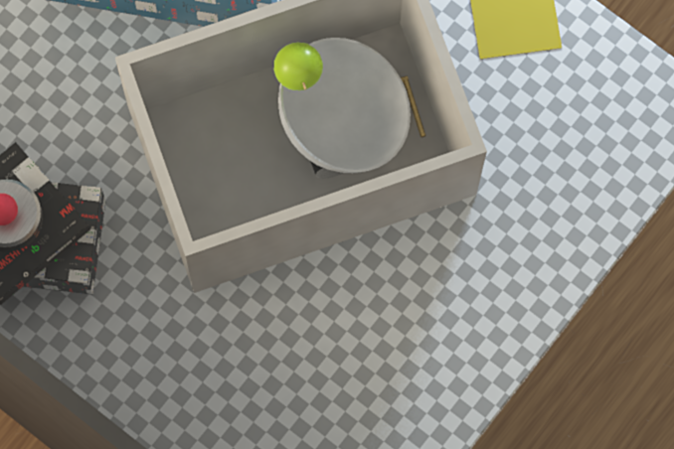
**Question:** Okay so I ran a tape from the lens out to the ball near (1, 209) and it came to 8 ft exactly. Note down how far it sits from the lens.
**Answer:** 8 ft.

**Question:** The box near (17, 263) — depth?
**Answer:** Approximately 8.2 ft.

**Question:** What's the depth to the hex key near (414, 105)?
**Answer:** Approximately 8.5 ft.

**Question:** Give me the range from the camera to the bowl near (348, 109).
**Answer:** Approximately 8.4 ft.

